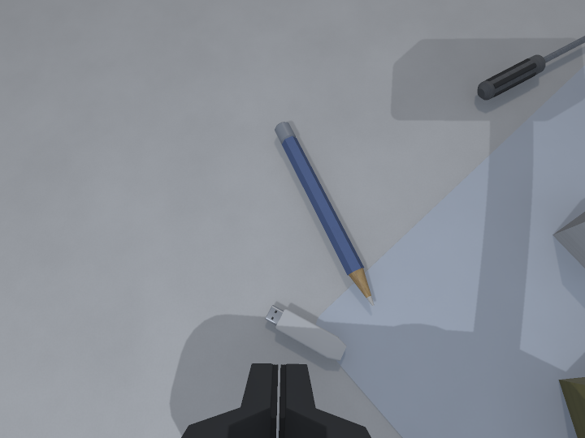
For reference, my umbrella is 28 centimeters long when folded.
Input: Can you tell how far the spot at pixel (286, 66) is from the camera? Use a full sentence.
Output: The camera sees the spot at pixel (286, 66) at a depth of 23.1 centimeters.
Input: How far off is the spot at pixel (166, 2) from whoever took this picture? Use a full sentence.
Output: The scene depth at the spot at pixel (166, 2) is 25.7 centimeters.
